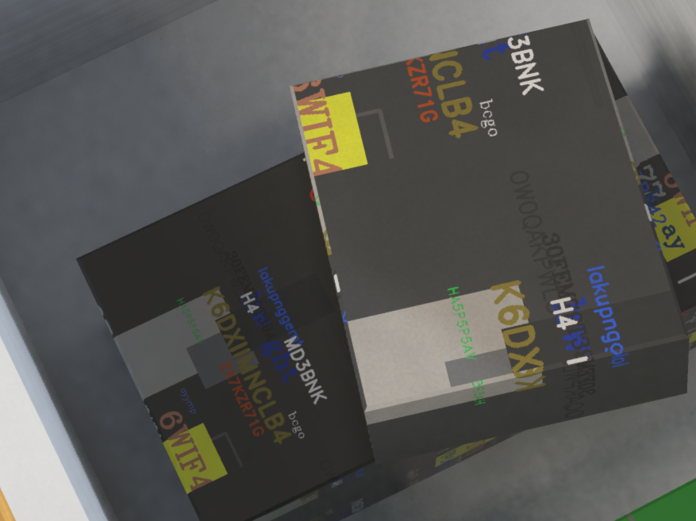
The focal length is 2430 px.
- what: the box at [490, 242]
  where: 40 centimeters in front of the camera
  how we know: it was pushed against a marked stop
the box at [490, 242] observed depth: 40 centimeters
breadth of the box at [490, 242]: 5 centimeters
